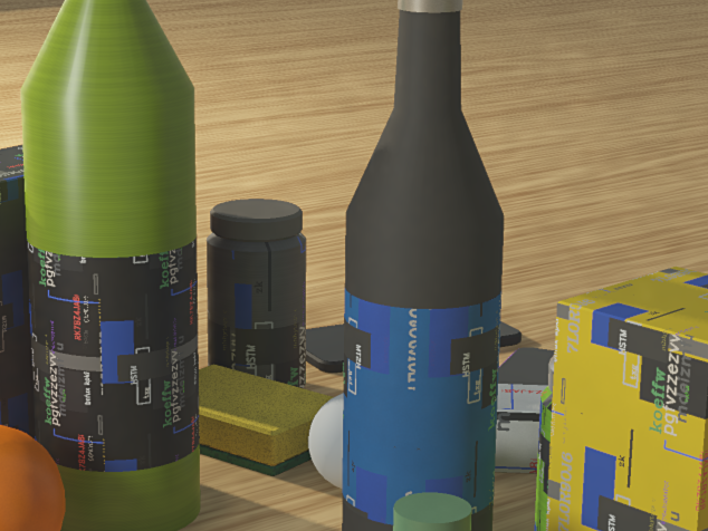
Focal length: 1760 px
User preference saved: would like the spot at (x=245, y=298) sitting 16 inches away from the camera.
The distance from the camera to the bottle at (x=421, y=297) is 32 inches.
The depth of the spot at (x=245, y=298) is 43 inches.
